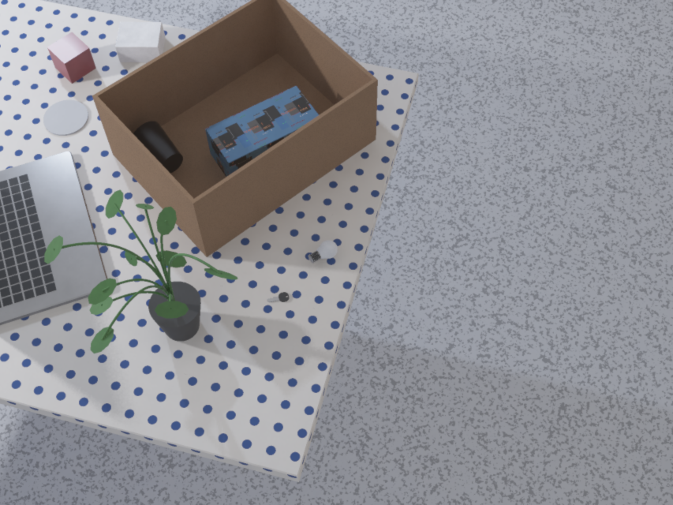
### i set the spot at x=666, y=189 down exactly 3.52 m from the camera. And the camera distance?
3.52 m

